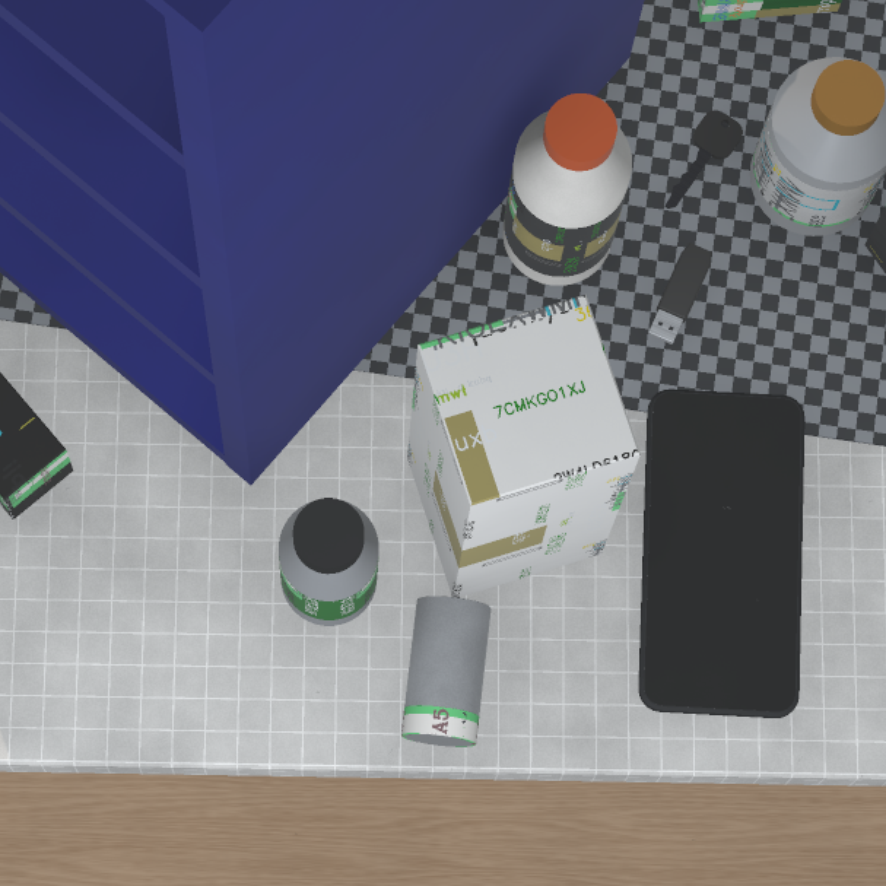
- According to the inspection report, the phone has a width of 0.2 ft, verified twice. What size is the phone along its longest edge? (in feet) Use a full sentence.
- The overall length of the phone works out to 0.4 ft.
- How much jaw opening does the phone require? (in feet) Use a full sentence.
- The true width of the phone is 0.2 ft.
